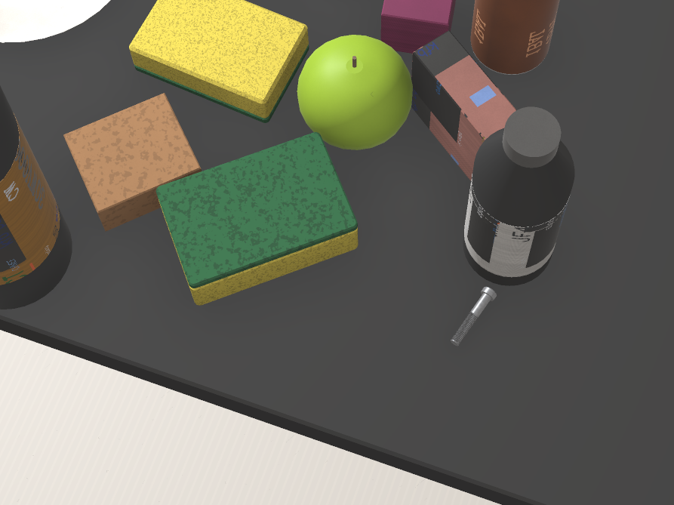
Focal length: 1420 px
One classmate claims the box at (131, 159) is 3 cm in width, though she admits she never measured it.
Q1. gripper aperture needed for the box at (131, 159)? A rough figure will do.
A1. 7 cm

